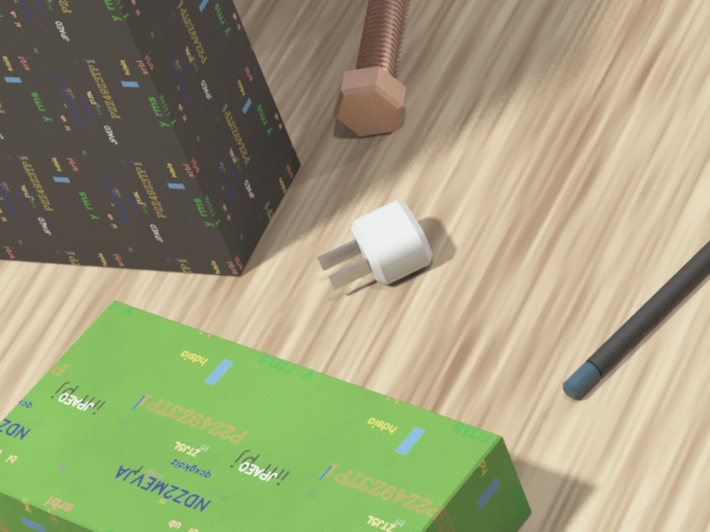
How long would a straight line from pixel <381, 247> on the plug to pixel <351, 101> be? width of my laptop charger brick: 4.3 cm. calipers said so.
8.7 cm

